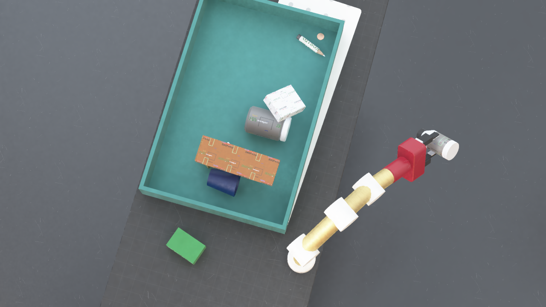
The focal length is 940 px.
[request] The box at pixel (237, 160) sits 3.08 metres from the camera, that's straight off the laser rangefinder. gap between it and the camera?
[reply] 3.08 metres
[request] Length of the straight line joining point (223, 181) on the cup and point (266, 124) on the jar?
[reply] 0.24 metres
